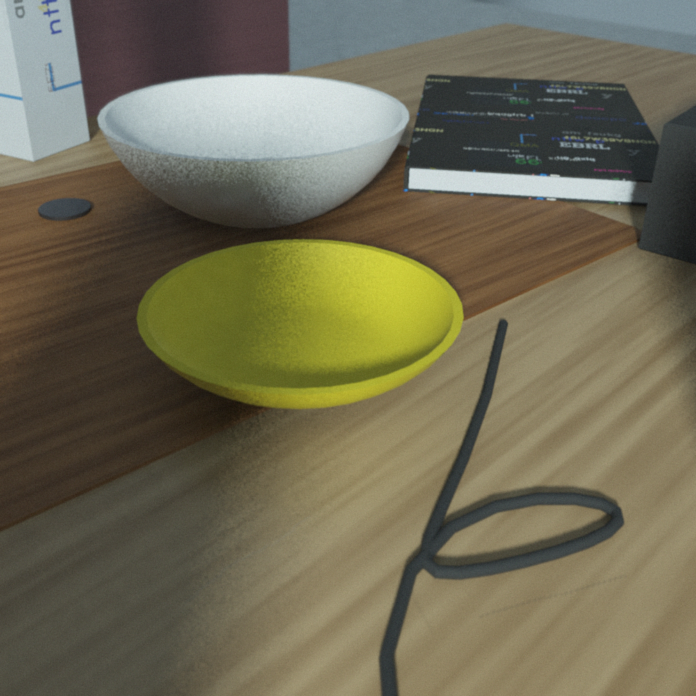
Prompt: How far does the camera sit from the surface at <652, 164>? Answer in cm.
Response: About 41.4 cm.

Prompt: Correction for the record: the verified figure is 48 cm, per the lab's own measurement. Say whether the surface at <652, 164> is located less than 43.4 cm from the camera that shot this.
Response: No.

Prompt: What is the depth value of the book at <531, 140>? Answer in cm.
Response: About 51.4 cm.

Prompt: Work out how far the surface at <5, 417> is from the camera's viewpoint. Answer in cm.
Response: About 29 cm.

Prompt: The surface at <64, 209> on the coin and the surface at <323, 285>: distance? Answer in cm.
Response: About 16.8 cm.

